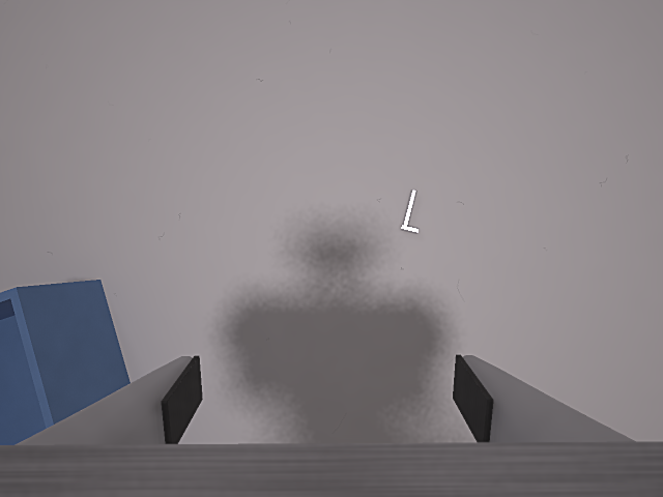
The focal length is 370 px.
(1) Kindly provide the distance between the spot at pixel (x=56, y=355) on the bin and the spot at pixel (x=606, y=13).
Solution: The distance is about 49.1 cm.
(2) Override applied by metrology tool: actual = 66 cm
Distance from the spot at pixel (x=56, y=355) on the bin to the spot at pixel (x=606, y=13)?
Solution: You said it's 66 cm.
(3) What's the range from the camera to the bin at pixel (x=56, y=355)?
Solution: The depth is 36 cm.
